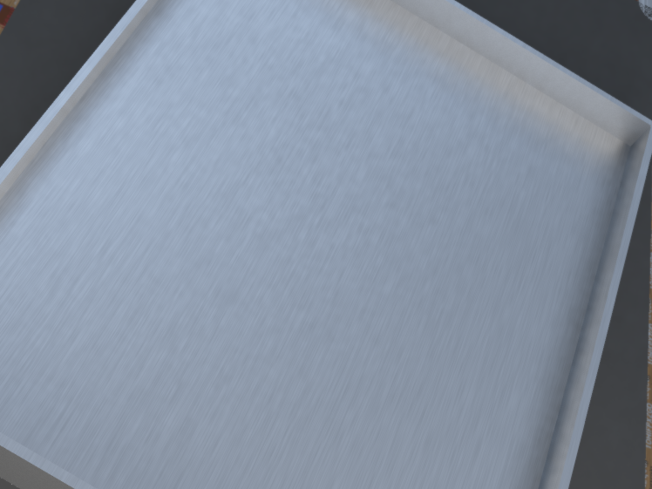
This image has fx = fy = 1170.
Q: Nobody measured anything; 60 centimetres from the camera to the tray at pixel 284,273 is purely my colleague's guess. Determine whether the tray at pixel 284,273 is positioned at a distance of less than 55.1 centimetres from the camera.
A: yes
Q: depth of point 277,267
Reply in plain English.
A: The depth is 43.3 centimetres.
